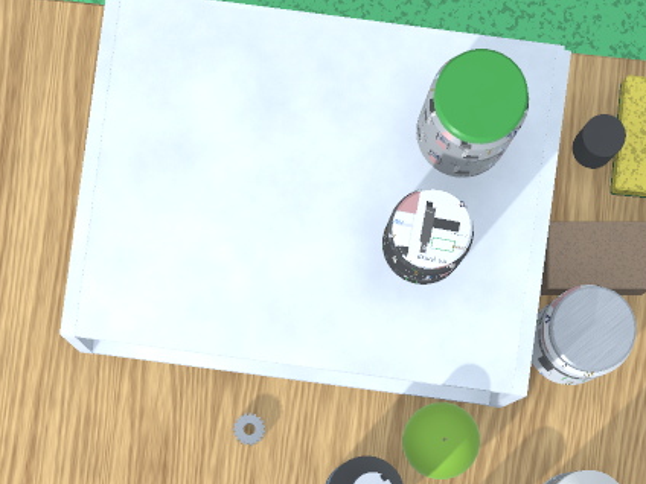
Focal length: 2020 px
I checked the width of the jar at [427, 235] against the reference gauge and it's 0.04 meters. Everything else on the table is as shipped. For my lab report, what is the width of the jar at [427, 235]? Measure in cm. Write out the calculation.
True size = 4.0 cm (given)
No estimate is needed, so the answer is 4.0 cm.
